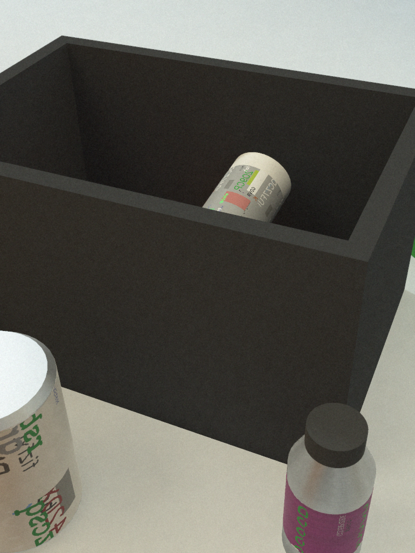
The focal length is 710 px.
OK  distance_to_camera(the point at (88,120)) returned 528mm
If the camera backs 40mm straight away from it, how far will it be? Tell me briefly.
That would be 568mm.
